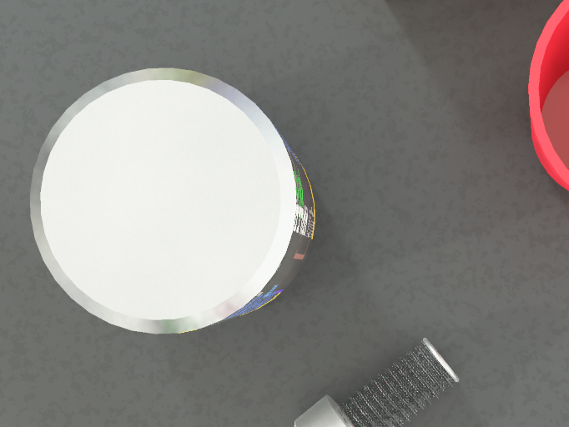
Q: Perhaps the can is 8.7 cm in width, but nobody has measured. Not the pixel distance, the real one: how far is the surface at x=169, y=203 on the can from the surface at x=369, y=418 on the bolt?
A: ~12.5 cm.
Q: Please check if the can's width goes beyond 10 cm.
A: No.
